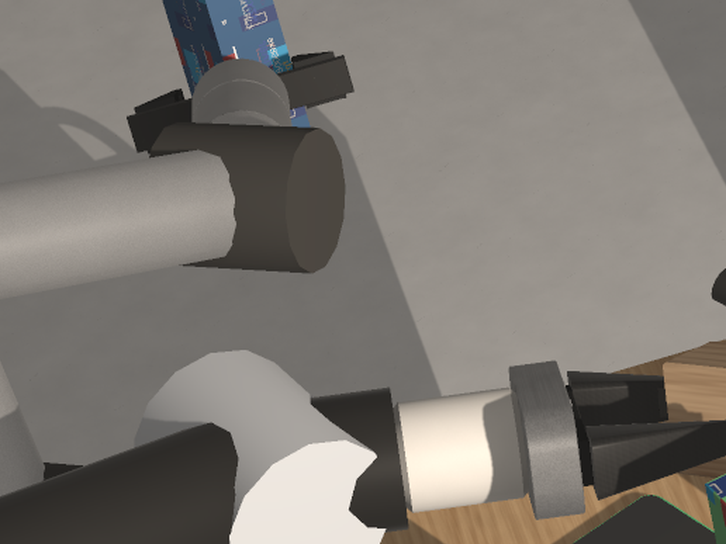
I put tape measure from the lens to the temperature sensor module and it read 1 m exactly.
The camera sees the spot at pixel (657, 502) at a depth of 2.1 m.
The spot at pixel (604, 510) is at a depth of 2.2 m.
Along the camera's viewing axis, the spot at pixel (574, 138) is 3.7 m out.
